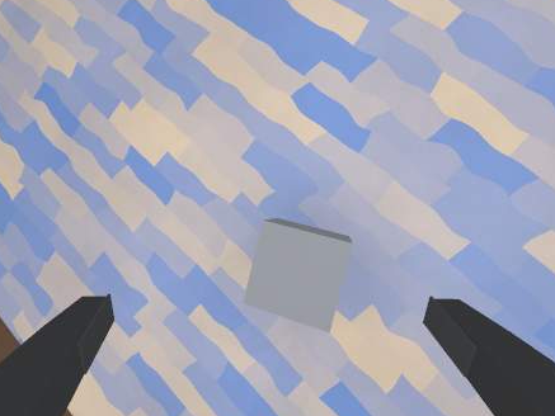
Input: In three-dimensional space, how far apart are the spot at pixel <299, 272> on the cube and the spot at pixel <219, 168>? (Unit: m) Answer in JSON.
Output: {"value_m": 0.075}
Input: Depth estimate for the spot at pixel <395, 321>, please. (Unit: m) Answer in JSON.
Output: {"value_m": 0.157}
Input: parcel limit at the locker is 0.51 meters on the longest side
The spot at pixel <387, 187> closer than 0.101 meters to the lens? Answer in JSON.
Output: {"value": false}
